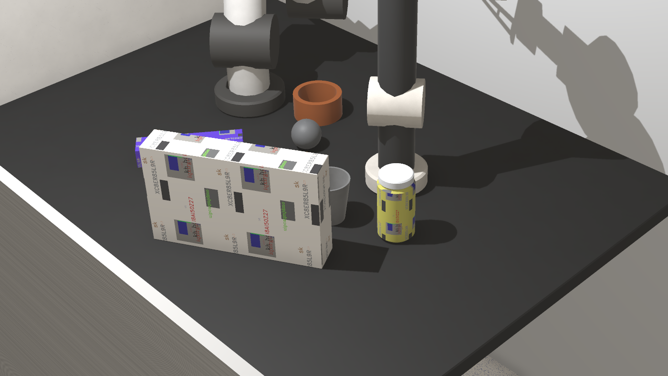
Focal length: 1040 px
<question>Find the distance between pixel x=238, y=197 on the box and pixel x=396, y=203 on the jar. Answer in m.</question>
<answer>roughly 0.25m</answer>
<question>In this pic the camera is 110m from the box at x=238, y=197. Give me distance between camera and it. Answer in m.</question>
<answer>It looks closer to 1.64m, so I'd double-check that 110m.</answer>
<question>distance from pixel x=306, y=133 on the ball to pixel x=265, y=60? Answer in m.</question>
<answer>roughly 0.18m</answer>
